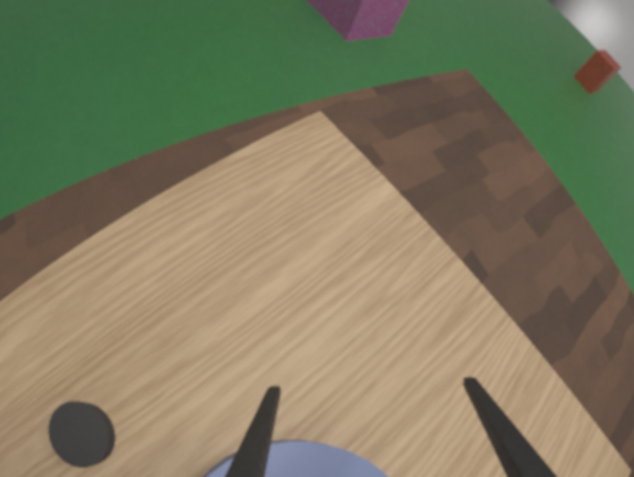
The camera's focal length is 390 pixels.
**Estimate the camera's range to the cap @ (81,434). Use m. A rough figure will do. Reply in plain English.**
I'd estimate 0.14 m.

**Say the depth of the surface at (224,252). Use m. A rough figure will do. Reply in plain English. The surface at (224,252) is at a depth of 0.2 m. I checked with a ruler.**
According to the information above, 0.2 m.

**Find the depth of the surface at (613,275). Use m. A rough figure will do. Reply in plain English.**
The depth is 0.27 m.

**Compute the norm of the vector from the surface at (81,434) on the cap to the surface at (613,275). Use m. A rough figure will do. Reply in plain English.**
0.39 m

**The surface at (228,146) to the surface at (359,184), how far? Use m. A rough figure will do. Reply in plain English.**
Straight line: 0.08 m.

